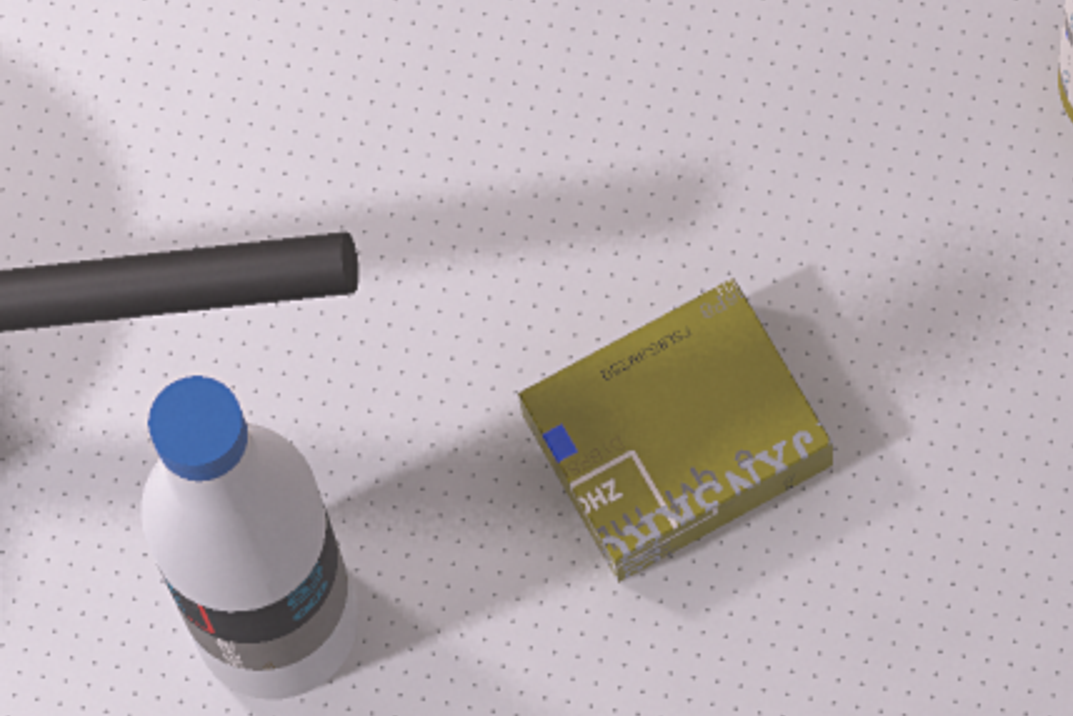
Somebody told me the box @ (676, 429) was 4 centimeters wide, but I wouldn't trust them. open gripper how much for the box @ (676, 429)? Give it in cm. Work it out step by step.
Distance from the camera ≈ 177.8 cm
Edge pixels: (565, 489), (787, 368)
Apparent span = √((787 − 565)² + (489 − 368)²) = 253 px
Focal length ≈ 4920 px
Physical span = distance from the camera × apparent span / focal length = 177.8 × 253 / 4920 = 9.1 cm
